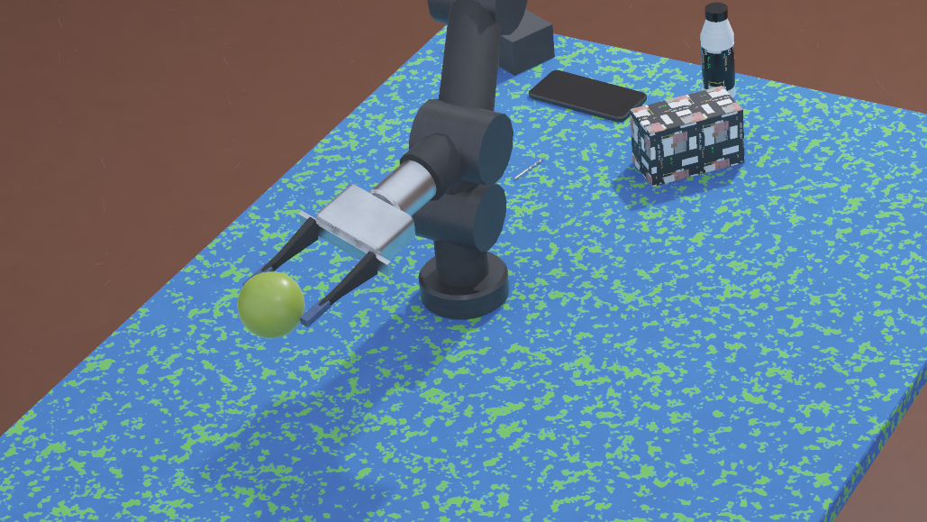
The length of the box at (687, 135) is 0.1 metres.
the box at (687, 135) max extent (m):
0.1
